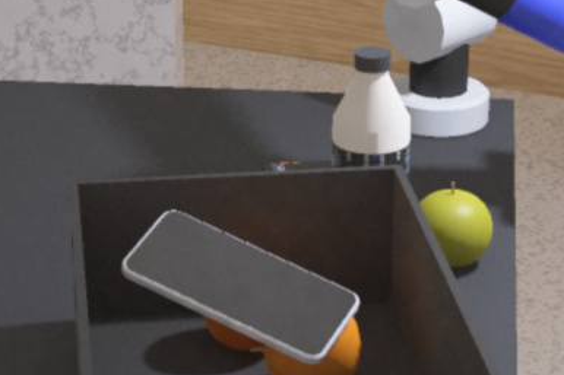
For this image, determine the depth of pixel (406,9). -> About 1.9 m
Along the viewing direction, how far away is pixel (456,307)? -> About 1.3 m
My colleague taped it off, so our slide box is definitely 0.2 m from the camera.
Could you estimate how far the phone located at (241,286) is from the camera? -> About 1.4 m
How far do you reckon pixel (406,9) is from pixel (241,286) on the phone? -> About 0.6 m
